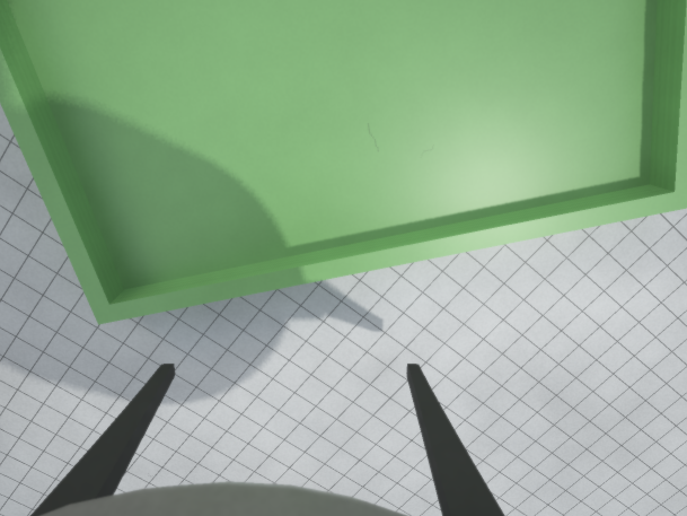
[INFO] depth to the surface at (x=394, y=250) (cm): 12
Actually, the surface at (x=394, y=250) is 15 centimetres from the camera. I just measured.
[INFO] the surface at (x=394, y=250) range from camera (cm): 15
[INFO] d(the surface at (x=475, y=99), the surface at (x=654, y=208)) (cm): 7
